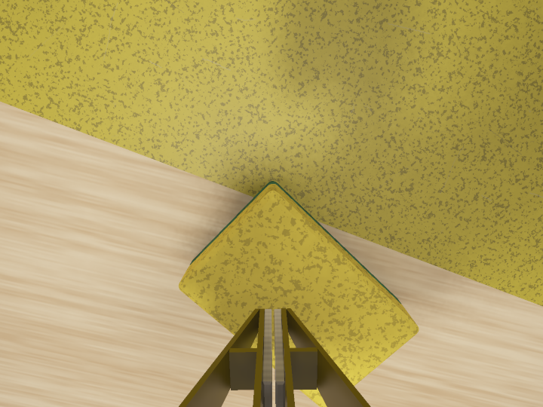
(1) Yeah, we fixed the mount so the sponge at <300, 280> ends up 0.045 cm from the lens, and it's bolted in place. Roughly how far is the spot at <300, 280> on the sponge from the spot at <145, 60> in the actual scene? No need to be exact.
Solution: 11 cm
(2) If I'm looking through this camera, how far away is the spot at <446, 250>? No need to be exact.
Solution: 16 cm
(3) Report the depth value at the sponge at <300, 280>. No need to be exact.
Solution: About 13 cm, going by the photo. Is 0.045 cm a typo?
